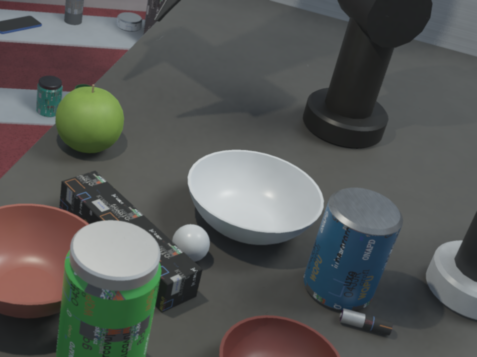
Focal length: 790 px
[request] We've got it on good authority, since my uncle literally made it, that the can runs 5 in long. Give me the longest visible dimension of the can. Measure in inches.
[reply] 5 in
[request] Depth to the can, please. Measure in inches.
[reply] approx. 30.4 in
